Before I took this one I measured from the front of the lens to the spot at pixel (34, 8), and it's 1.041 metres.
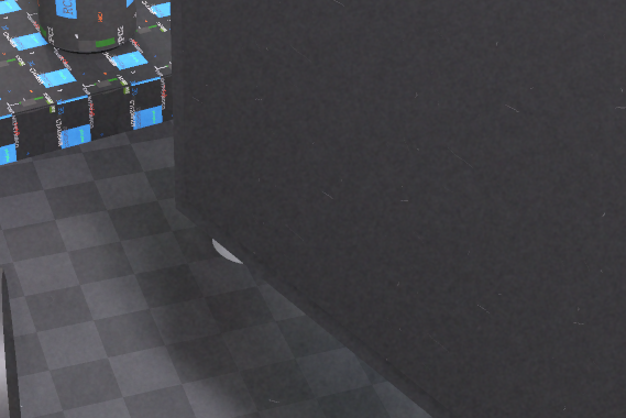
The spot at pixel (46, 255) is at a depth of 0.879 metres.
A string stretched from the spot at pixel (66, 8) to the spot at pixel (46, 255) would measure 0.183 metres.
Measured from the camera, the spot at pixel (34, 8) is 1.041 metres away.
